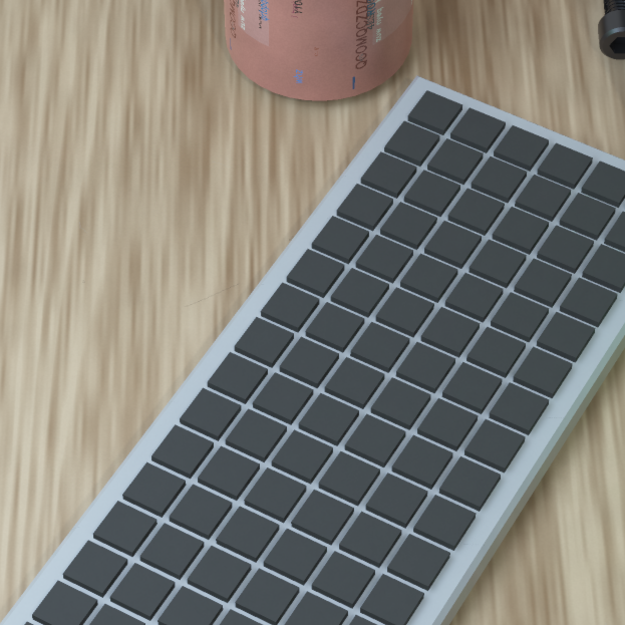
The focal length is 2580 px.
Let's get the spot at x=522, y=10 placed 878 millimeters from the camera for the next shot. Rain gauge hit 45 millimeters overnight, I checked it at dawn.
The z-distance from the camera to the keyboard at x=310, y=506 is 896 millimeters.
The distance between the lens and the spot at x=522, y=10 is 1075 millimeters.
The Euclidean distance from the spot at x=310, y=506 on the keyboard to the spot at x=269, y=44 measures 212 millimeters.
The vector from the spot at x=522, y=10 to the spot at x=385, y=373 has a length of 212 millimeters.
